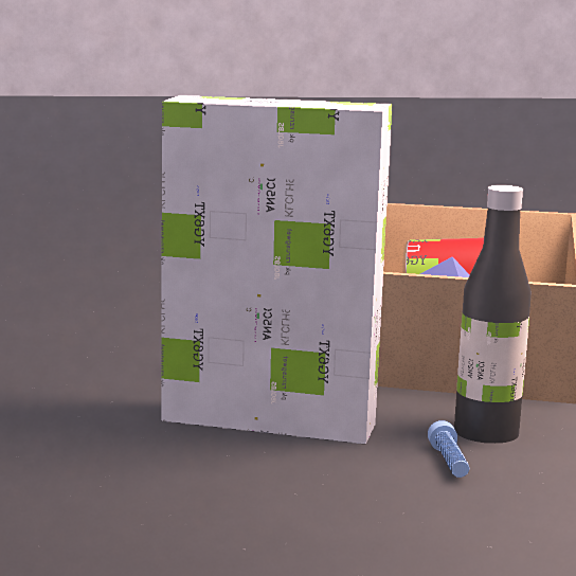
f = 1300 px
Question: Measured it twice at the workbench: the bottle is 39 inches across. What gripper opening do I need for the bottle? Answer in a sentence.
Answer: About 2.3 inches, going by the photo. Is 39 inches a typo?

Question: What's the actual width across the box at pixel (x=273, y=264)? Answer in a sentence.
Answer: I'd estimate 7.9 inches.

